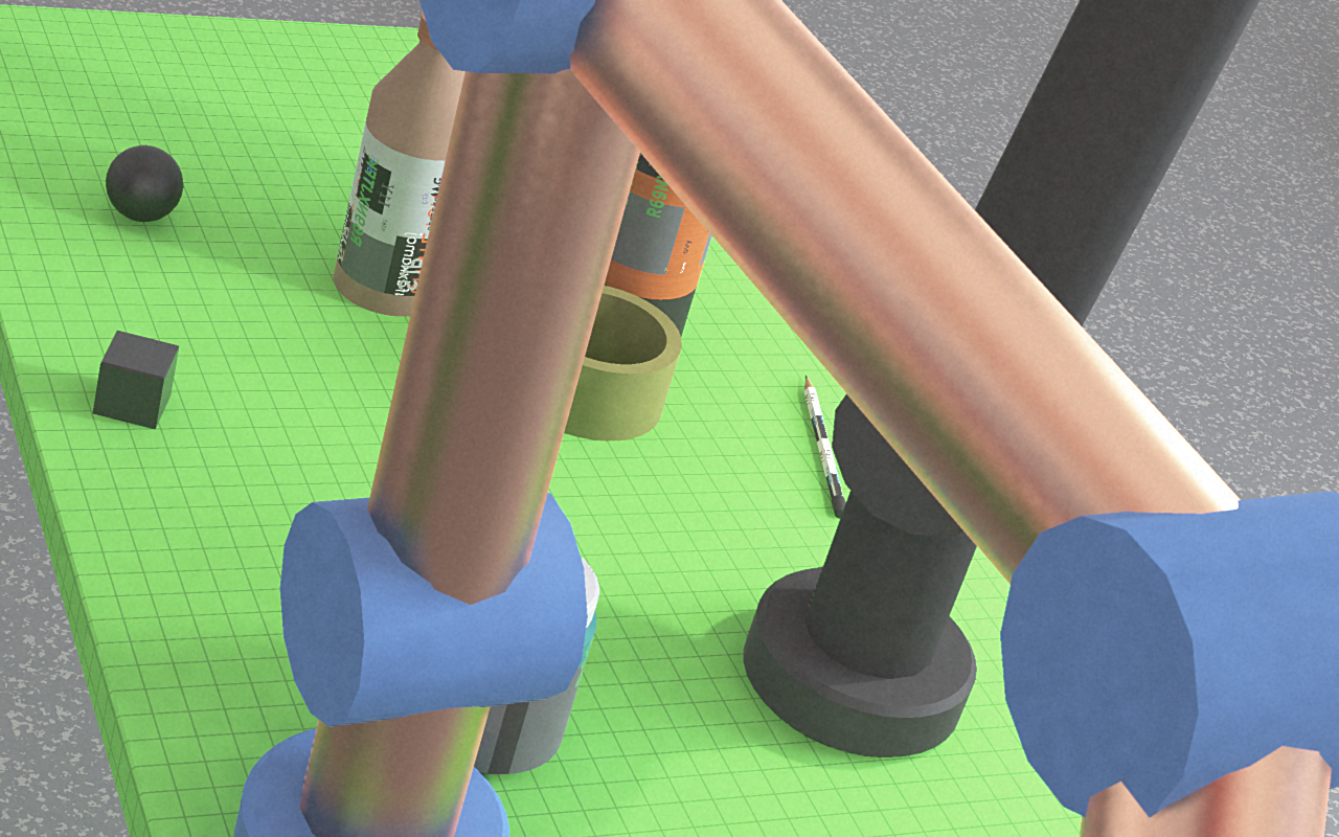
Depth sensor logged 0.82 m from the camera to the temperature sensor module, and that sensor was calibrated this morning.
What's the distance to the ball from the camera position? 1.52 m
